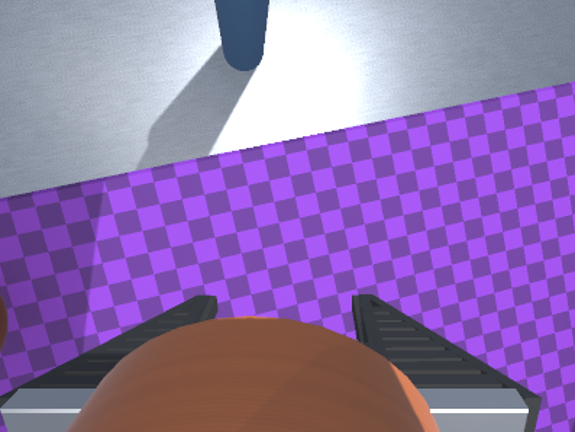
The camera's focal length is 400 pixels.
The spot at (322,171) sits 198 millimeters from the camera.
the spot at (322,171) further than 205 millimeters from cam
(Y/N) N.
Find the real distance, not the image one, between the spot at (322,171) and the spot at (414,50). 847 millimeters.
